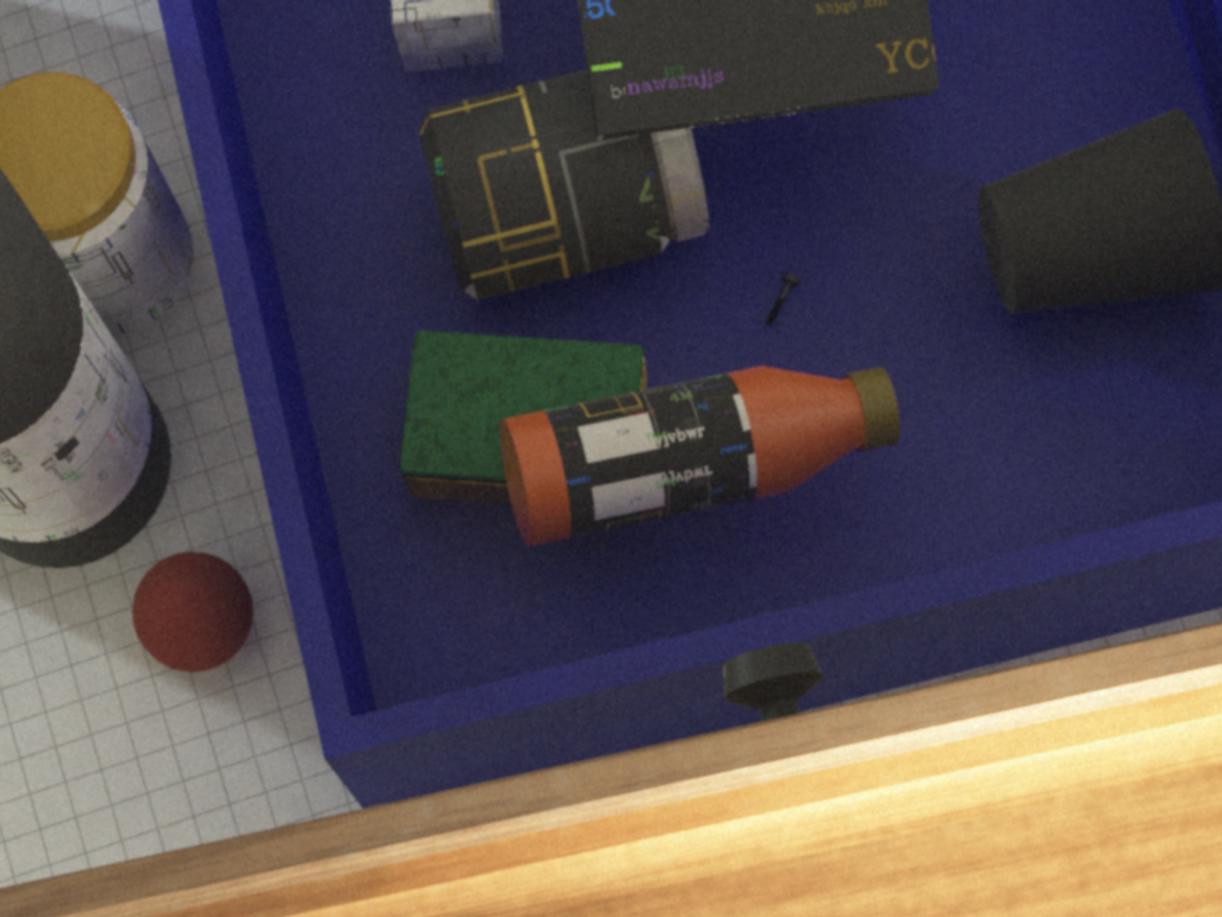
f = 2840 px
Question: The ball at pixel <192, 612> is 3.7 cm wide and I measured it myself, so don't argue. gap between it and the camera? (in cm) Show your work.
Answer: Actual size = 3.7 cm (as stated)
Opposite edges: (150, 653), (234, 570)
Apparent size = √((234 - 150)² + (653 - 570)²) = 118 px
Depth = focal length · actual size / apparent size = 2840 · 3.7 / 118 = 89.1 cm
